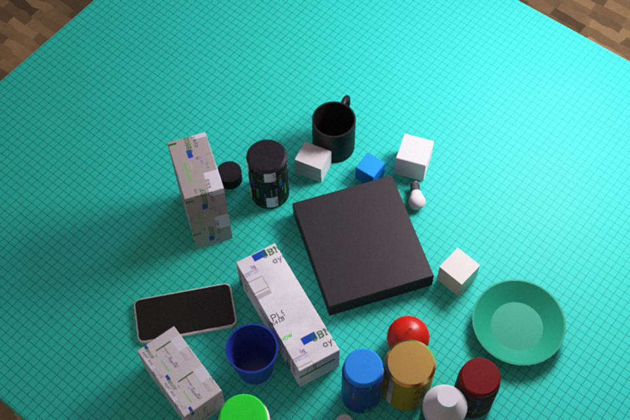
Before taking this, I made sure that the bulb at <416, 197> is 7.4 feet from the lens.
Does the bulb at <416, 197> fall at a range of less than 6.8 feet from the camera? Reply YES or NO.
NO
